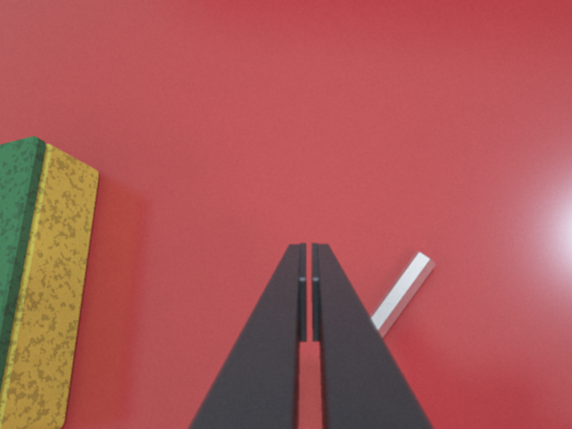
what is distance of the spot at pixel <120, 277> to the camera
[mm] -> Maybe 206 millimetres.
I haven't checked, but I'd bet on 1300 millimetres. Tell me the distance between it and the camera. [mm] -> Depth: 206 millimetres.
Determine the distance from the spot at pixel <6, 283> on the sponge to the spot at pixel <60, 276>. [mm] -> That's roughly 23 millimetres.
